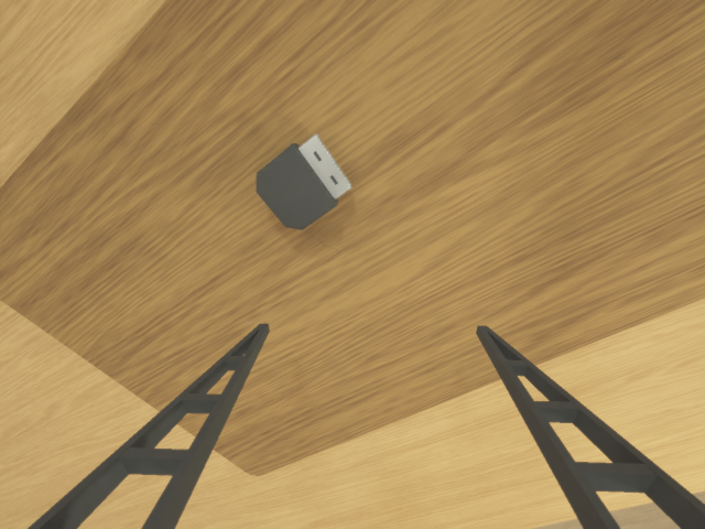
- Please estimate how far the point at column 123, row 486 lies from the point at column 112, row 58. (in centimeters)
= 35.6
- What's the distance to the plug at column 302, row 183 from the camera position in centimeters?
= 12.3
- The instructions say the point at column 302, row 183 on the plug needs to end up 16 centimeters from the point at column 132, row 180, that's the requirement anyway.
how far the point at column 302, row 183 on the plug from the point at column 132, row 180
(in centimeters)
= 8.8
